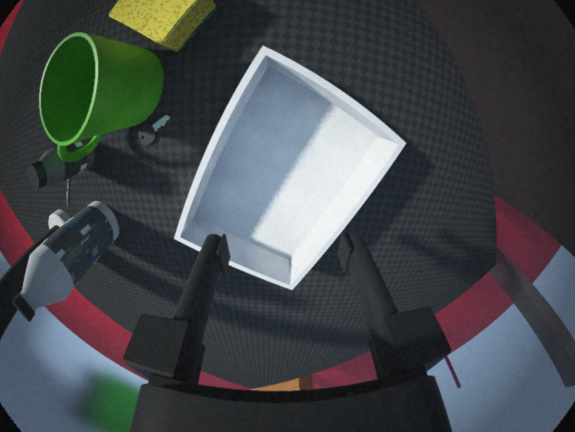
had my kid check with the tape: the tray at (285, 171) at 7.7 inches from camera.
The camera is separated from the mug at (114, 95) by 3.7 inches.
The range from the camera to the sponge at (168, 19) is 3.7 inches.
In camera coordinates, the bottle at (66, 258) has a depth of 5 inches.
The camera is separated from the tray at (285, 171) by 7.7 inches.
